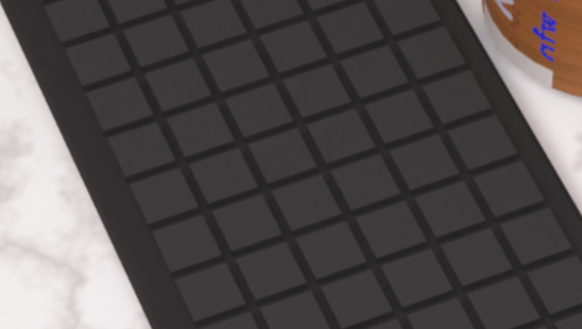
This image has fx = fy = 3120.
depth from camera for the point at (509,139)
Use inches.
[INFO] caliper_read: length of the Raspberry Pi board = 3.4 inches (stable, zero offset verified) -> 36.8 inches
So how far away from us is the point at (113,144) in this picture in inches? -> 37 inches
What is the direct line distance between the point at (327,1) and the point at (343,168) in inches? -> 2.6 inches
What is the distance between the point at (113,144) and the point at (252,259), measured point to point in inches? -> 2.4 inches
